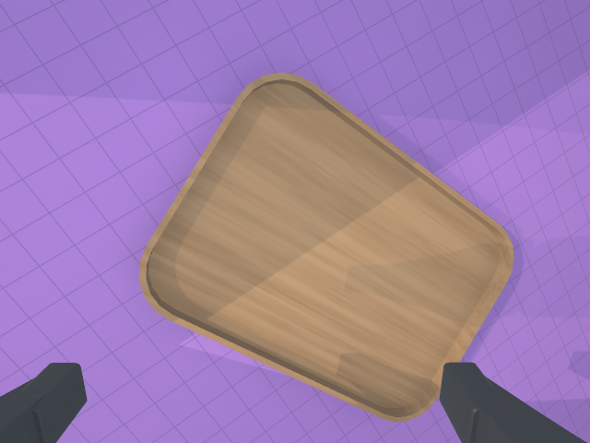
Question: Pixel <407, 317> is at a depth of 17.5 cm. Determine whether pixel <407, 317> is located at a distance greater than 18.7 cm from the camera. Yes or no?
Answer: no

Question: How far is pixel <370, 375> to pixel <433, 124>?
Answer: around 12.4 cm

